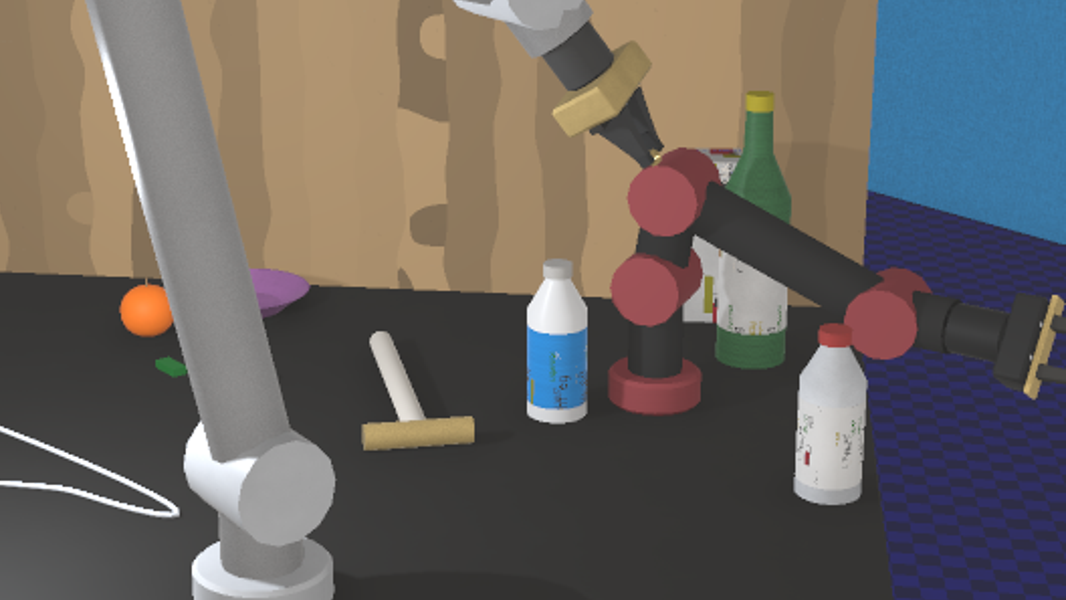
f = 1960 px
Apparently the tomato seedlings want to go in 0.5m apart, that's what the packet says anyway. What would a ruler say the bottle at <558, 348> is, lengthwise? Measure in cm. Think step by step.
Distance ~ 199.3 cm
Opposite edges: (557, 259), (557, 421)
Size in pixels = 421 - 259 = 162 px
Physical size = distance * size in pixels / focal length = 199.3 * 162 / 1960 = 16.5 cm
